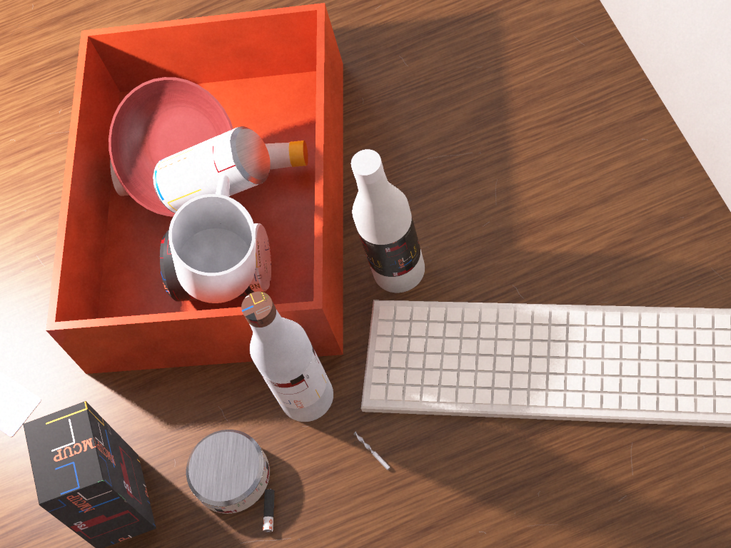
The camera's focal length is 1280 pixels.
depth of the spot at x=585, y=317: about 1.4 m
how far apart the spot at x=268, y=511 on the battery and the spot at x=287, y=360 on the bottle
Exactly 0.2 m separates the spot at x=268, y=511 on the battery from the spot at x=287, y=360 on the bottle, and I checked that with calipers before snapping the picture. 0.2 m
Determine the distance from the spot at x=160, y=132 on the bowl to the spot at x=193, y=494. about 0.5 m
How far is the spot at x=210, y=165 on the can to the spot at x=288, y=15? about 0.3 m
